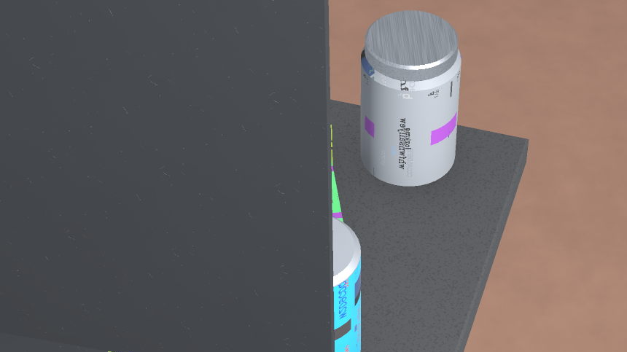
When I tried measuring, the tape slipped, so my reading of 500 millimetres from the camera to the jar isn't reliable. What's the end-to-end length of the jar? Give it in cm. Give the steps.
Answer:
Distance ~ 115.6 cm
Edges: (411, 10), (411, 186)
Size in pixels = 186 - 10 = 176 px
Focal length ~ 1480 px
Physical size = distance * size in pixels / focal length = 115.6 * 176 / 1480 = 13.7 cm
